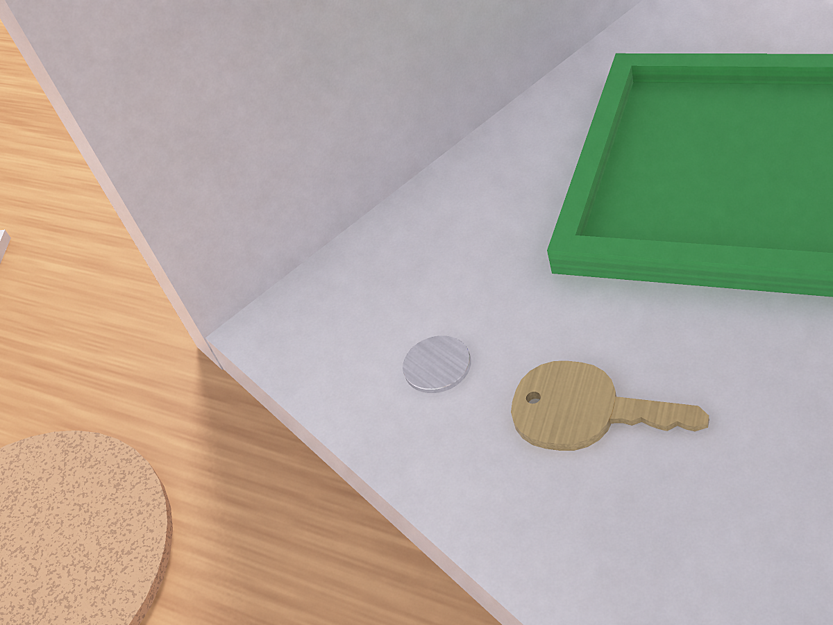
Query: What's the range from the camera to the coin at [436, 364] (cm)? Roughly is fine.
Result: 31
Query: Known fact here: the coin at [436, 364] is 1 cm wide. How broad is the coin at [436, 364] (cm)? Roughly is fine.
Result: 1
